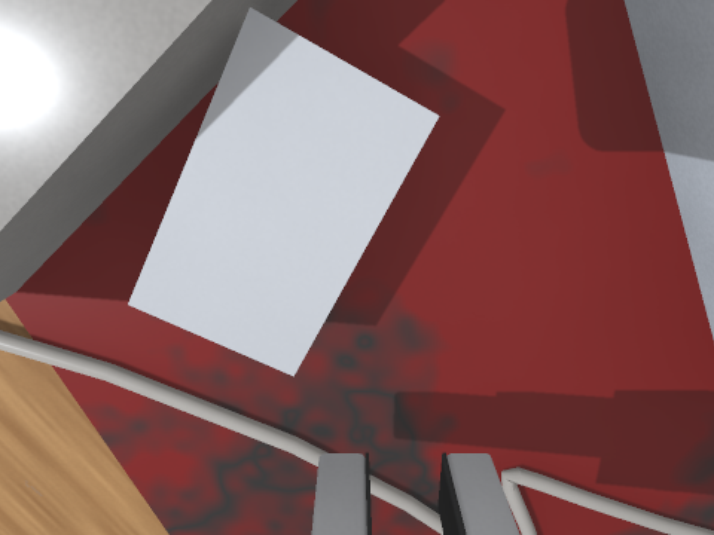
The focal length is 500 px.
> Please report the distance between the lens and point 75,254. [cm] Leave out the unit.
10.1
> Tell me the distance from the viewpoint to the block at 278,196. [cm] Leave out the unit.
7.5
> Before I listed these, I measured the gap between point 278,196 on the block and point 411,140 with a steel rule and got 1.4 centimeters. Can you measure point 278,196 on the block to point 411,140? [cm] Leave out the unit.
1.4
